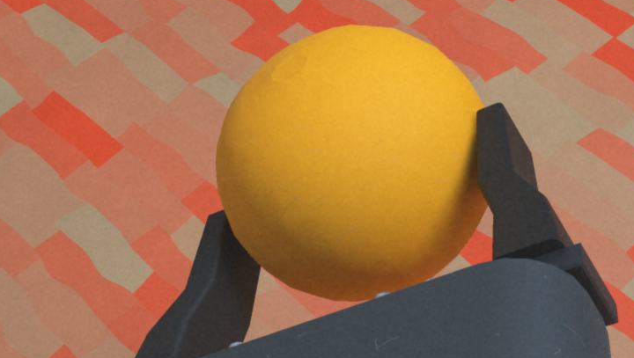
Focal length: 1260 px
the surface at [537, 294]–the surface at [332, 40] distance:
92 mm.
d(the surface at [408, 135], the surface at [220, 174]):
48 mm.
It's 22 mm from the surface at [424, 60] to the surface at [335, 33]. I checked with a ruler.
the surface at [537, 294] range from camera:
220 mm.
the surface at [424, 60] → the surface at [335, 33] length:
22 mm.
